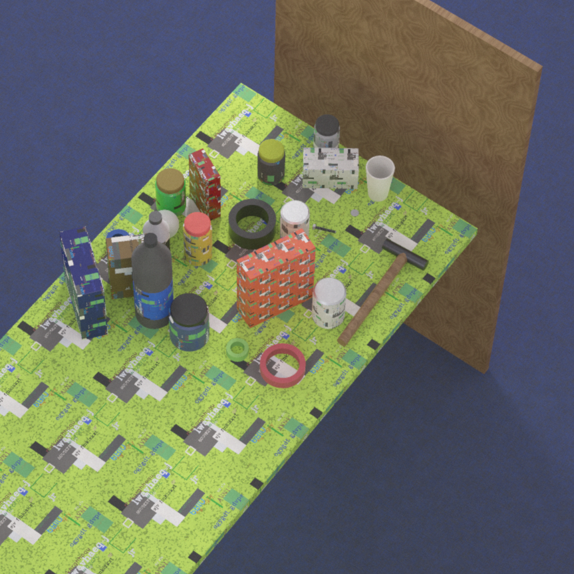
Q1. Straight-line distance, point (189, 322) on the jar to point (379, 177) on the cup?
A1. roughly 0.63 m

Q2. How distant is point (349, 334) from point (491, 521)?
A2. roughly 1 m

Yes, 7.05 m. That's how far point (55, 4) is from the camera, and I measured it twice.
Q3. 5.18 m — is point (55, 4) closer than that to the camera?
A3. no

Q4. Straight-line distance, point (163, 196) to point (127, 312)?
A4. roughly 0.28 m

